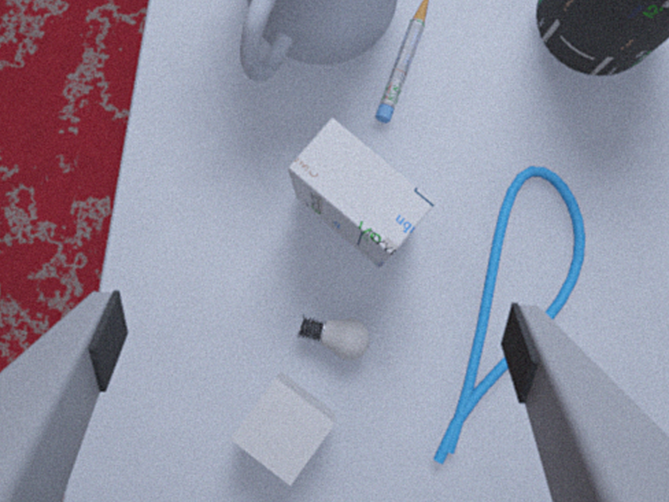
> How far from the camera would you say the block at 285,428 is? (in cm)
31.6
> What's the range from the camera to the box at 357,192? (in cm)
29.2
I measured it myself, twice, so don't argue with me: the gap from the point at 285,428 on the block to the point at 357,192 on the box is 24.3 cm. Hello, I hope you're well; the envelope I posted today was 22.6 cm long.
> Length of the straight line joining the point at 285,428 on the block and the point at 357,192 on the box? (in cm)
24.3
